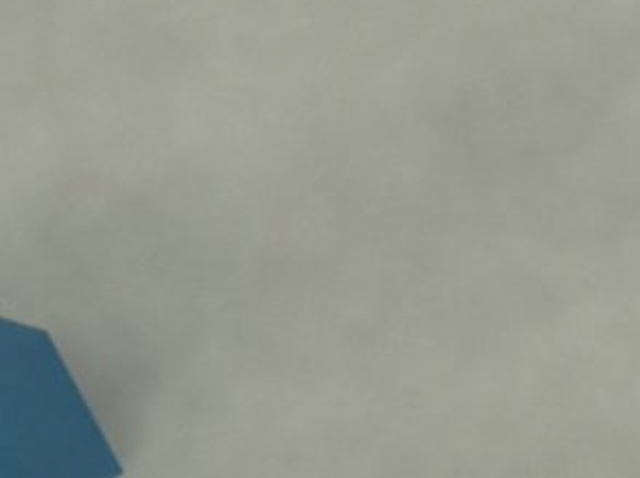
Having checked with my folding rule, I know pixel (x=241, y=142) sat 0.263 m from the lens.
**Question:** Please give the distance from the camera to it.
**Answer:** 0.263 m

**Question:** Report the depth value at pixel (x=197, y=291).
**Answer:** Around 0.252 m

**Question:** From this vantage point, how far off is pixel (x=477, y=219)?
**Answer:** Around 0.25 m

